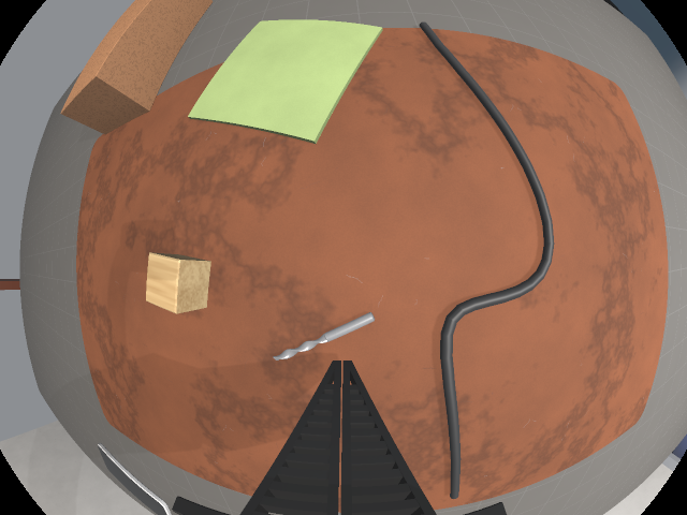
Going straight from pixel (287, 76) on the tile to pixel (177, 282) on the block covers 14 centimeters.
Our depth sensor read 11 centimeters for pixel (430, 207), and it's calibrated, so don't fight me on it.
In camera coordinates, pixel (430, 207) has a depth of 11 centimeters.
